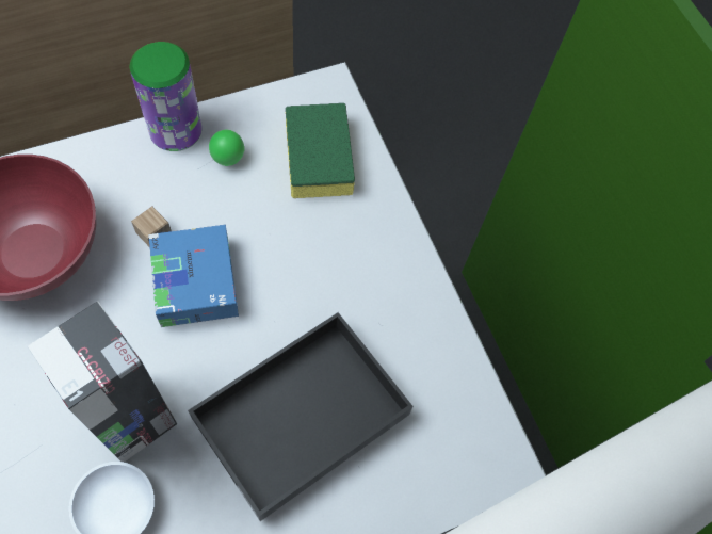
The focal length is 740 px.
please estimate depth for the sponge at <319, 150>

about 87.1 cm

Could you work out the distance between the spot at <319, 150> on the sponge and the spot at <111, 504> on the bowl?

about 45.8 cm

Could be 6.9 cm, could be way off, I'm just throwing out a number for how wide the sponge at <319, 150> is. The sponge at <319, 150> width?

about 7.5 cm

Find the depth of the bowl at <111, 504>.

about 73.1 cm

